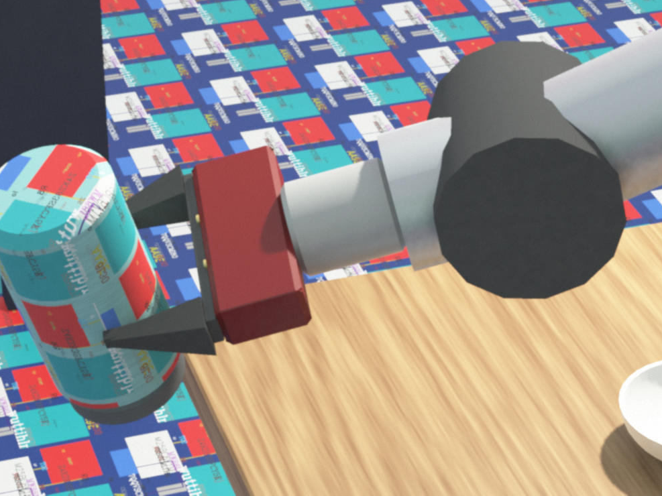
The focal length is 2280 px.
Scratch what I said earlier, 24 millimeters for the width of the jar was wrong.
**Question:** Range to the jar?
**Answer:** 1158 millimeters

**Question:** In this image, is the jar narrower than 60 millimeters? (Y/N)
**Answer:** N

